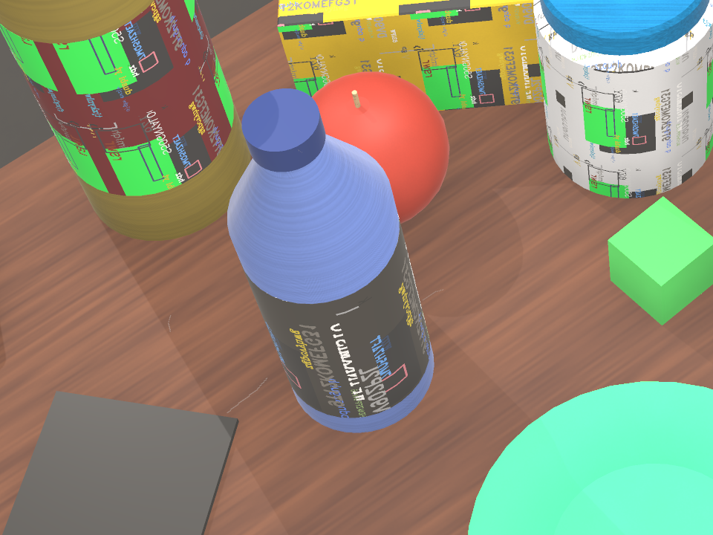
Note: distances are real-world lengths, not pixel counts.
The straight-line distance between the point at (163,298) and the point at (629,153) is 24 centimeters.
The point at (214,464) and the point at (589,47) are 25 centimeters apart.
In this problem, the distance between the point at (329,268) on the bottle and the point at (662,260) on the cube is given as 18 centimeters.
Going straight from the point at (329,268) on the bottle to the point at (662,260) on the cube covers 18 centimeters.
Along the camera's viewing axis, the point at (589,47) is 74 centimeters out.
